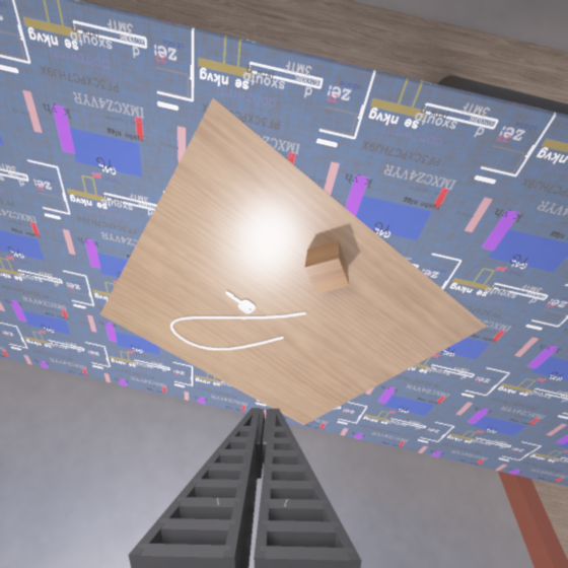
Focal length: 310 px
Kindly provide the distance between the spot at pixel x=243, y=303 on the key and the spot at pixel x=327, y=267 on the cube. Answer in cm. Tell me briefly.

Roughly 17.2 centimeters in a straight line.

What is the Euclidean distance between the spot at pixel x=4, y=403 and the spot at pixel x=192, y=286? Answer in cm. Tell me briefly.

Straight line: 77.3 centimeters.

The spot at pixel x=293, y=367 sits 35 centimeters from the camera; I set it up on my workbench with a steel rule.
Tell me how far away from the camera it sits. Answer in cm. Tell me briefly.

The camera is 35 centimeters from the spot at pixel x=293, y=367.

